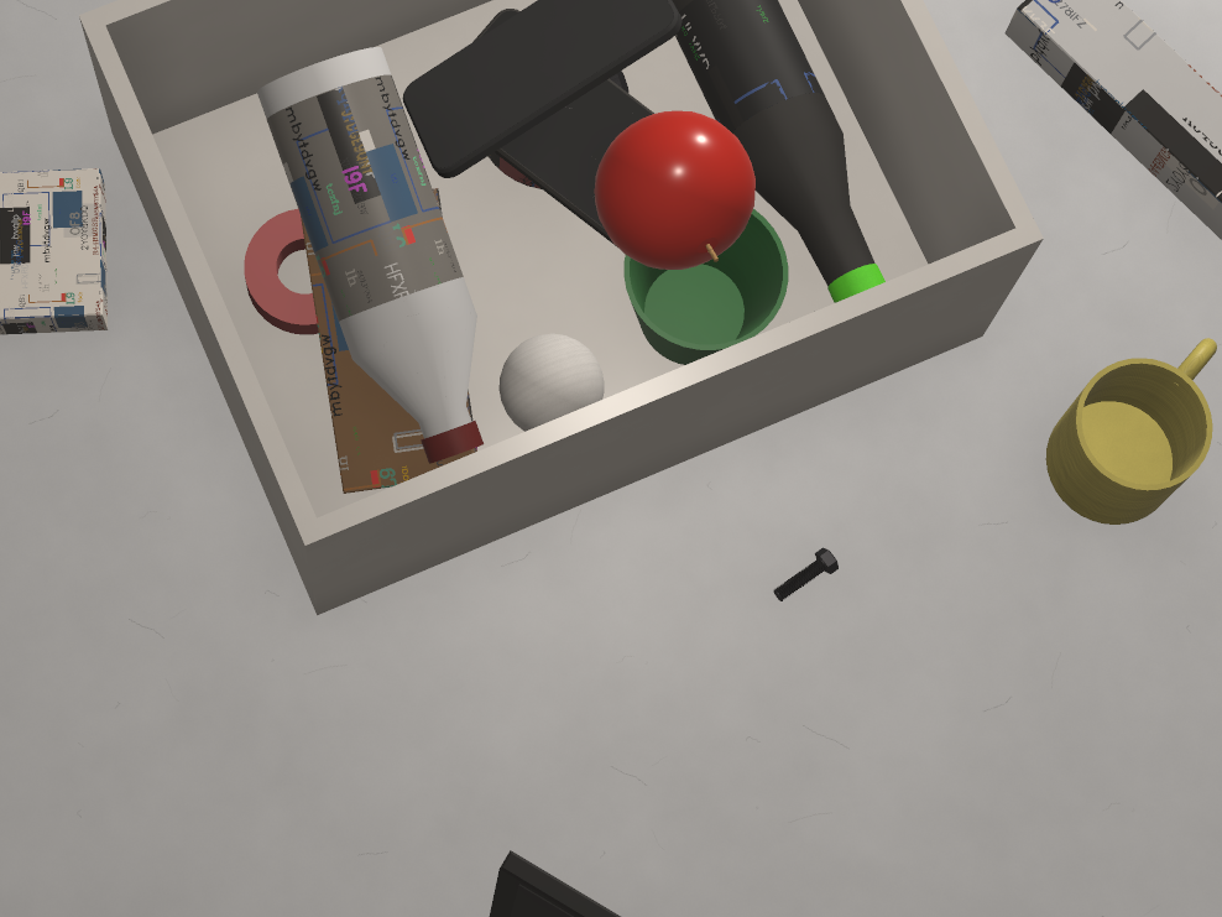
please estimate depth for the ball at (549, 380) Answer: Roughly 1.59 m.
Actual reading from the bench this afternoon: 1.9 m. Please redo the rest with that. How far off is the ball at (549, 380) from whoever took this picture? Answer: That's given as 1.9 m.
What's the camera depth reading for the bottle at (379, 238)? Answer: Depth: 1.8 m.
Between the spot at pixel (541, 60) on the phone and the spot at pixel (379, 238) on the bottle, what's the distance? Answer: It comes to 0.17 m.
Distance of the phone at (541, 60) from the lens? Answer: 1.87 m.
